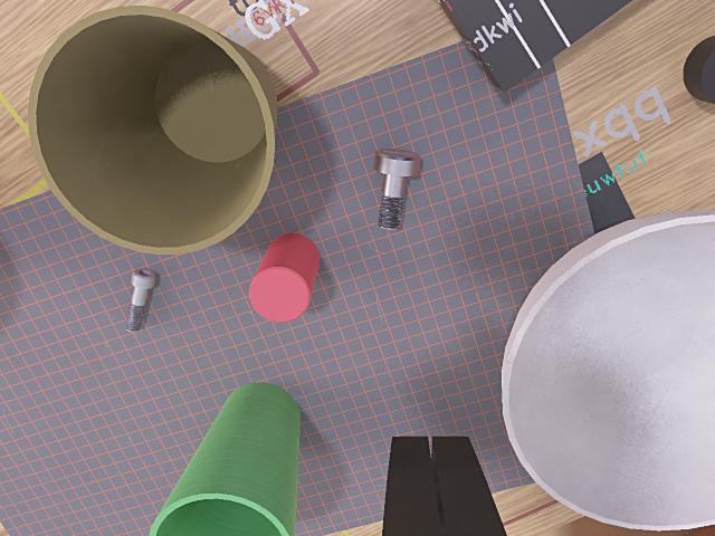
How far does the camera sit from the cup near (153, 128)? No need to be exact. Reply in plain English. The scene depth at the cup near (153, 128) is 13in.
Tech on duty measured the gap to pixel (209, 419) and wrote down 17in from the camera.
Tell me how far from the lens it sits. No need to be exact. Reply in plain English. Measured from the camera, pixel (209, 419) is 17in away.
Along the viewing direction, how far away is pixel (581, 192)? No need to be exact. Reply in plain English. Seen from the camera, pixel (581, 192) lies at a depth of 14in.
